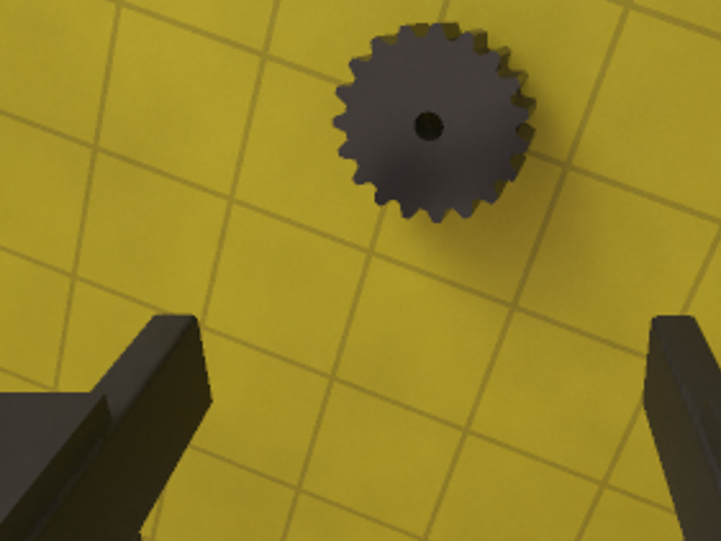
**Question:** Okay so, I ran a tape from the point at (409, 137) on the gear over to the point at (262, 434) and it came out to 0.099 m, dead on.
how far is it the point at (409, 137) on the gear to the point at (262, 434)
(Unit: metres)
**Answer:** 0.099

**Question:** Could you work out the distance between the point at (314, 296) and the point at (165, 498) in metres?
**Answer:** 0.081

